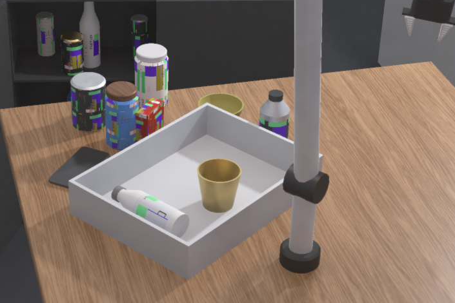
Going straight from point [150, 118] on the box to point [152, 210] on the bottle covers 0.3m.
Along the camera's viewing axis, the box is 2.4m out.
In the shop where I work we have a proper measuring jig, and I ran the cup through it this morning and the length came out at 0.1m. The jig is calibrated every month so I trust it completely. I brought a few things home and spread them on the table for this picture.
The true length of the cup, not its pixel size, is 0.1m.
